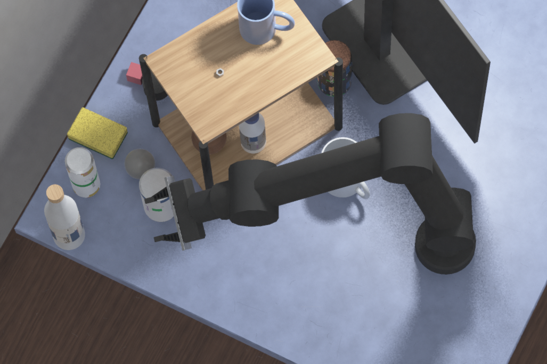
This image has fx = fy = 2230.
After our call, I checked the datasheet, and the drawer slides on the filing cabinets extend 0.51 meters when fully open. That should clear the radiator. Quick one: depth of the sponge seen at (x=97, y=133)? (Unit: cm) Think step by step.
Real size ≈ 6.8 cm
Edges: (90, 149), (104, 117)
Apparent size = √((104 - 90)² + (149 - 117)²) = 35 px
Distance = focal length × real size / apparent size = 2230 × 6.8 / 35 = 433.3 cm
